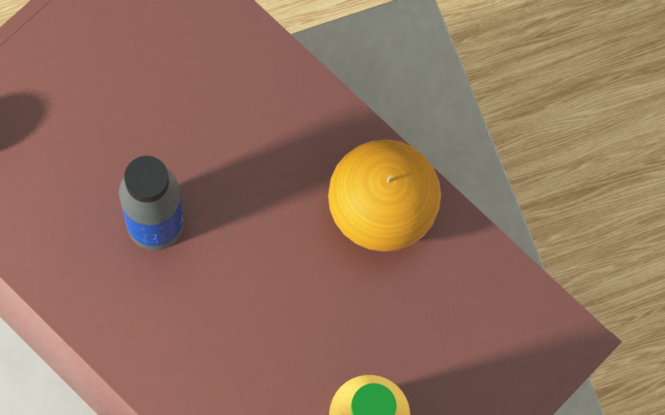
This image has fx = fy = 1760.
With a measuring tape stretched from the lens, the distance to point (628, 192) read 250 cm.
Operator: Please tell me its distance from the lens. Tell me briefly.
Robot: Along the camera's viewing axis, point (628, 192) is 250 cm out.
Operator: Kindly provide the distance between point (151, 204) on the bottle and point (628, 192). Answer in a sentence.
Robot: The segment joining point (151, 204) on the bottle and point (628, 192) has a length of 137.6 cm.
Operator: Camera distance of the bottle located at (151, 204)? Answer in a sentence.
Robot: In camera coordinates, the bottle located at (151, 204) has a depth of 123.8 cm.
